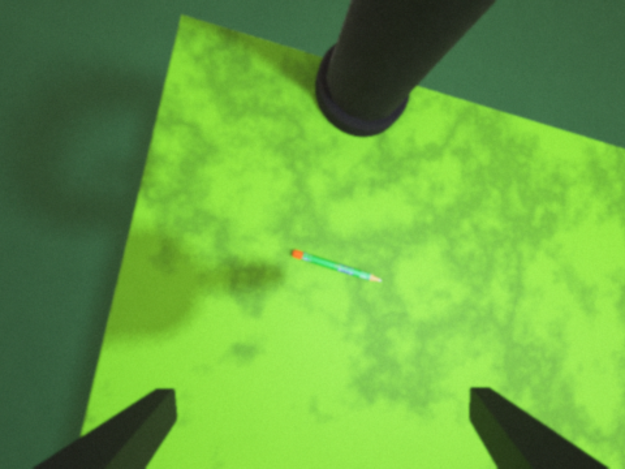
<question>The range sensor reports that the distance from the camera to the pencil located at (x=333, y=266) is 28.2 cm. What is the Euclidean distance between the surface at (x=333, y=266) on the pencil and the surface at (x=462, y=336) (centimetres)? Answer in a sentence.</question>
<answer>The surface at (x=333, y=266) on the pencil and the surface at (x=462, y=336) are 15.4 cm apart.</answer>
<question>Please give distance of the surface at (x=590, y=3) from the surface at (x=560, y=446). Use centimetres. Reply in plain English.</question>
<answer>Straight-line distance, the surface at (x=590, y=3) to the surface at (x=560, y=446): 221 cm.</answer>
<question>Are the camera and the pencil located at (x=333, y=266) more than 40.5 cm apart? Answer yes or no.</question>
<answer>No</answer>
